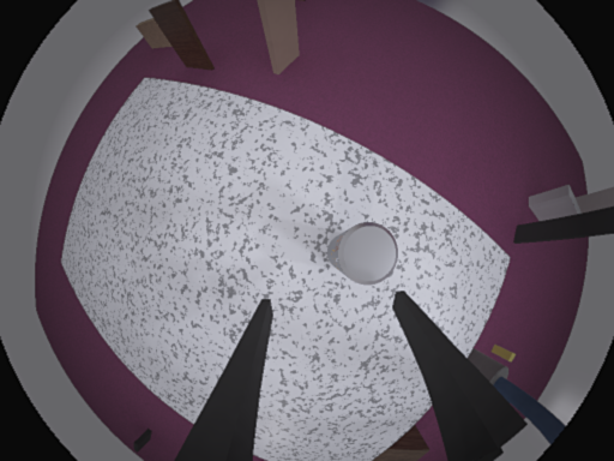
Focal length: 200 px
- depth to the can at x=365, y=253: 157 mm
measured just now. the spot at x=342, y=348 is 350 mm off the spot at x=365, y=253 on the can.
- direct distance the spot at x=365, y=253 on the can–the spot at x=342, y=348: 350 mm
